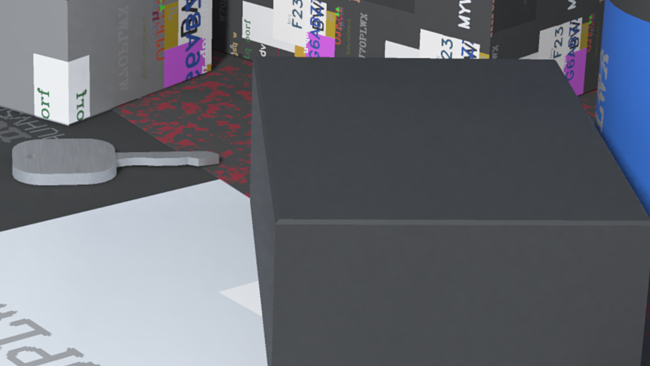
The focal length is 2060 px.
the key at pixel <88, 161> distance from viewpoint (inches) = 21.8
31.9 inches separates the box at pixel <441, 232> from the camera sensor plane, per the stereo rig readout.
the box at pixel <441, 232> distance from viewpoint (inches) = 31.9
